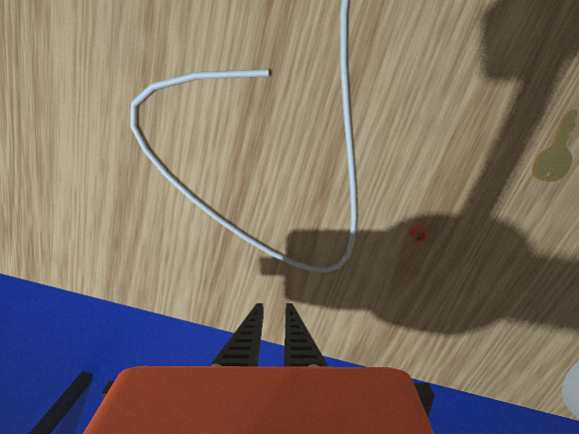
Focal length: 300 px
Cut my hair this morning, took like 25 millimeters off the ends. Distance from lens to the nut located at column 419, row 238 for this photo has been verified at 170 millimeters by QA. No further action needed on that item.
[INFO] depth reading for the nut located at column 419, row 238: 170 millimeters
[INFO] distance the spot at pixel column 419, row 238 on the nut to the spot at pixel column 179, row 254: 143 millimeters
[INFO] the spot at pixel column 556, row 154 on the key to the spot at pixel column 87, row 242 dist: 266 millimeters
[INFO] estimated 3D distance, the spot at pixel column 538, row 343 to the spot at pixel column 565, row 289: 41 millimeters
